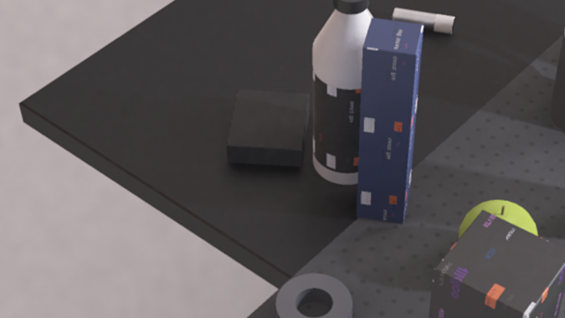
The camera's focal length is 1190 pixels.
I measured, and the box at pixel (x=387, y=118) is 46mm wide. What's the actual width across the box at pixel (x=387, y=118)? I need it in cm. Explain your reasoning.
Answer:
Real size = 4.6 cm (as stated)
No estimate is needed, so the answer is 4.6 cm.
